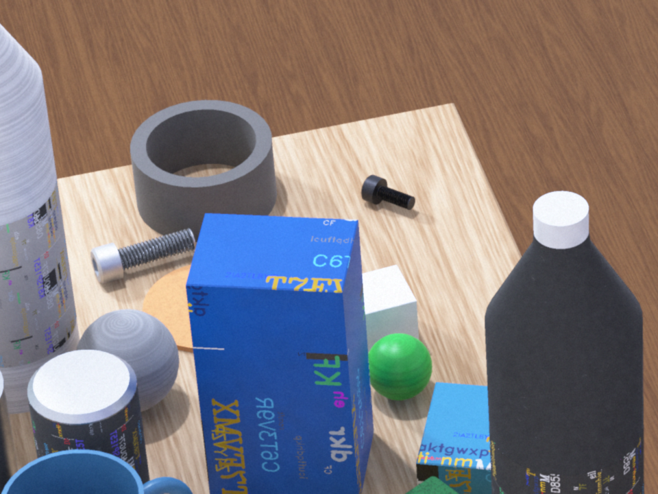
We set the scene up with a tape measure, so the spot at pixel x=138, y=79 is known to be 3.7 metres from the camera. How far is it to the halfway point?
1.85 metres
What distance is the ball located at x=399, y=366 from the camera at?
2.21 metres
